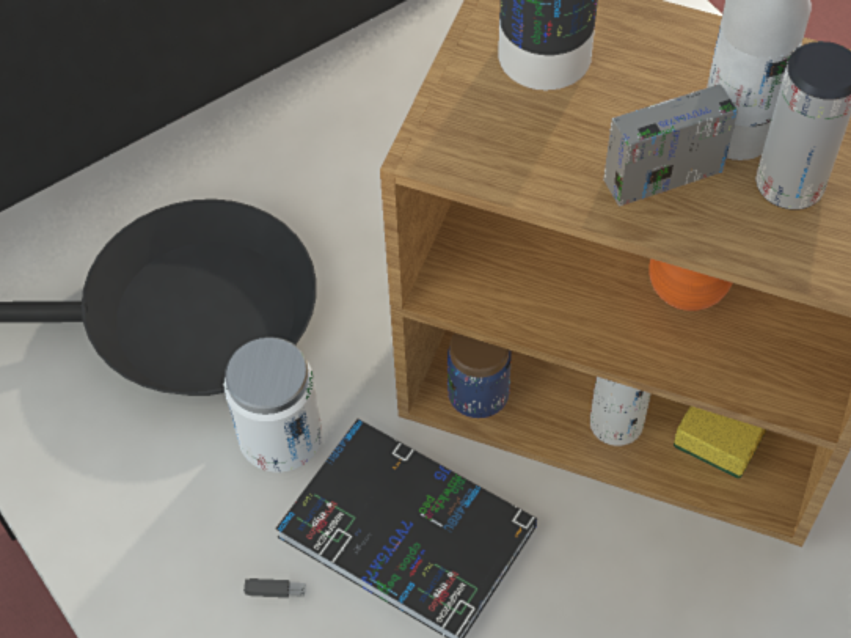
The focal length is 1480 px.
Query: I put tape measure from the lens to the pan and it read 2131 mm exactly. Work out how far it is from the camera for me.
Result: 2131 mm
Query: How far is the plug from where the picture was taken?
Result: approximately 1890 mm
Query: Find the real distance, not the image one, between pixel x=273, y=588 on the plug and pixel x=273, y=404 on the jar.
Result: approximately 241 mm
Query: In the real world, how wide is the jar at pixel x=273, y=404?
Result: approximately 109 mm
